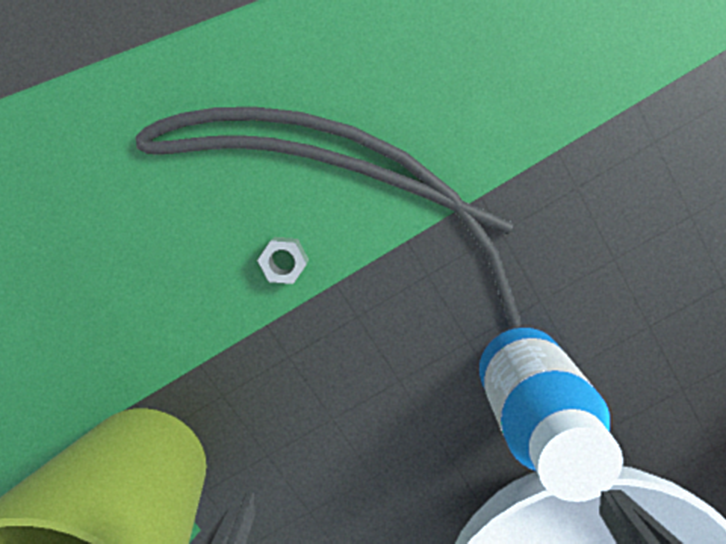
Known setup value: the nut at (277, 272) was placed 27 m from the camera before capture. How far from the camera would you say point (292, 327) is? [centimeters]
Roughly 28.5 centimeters
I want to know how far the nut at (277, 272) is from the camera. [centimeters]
About 27.1 centimeters, going by the photo. Is 27 m a typo?
